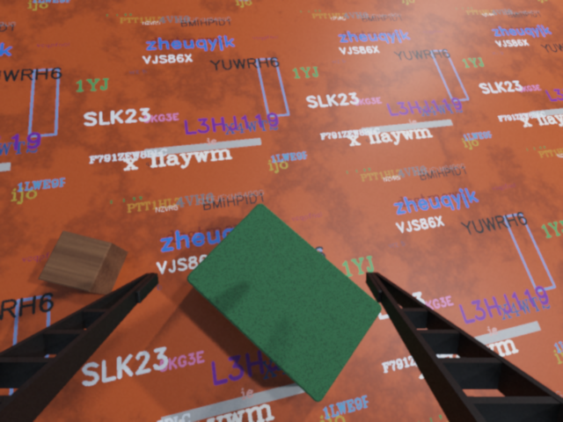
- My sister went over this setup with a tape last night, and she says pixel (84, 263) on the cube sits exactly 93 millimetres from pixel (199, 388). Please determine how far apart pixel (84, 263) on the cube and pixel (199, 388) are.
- The stated value is 93 millimetres.
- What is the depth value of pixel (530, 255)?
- It's 223 millimetres away.
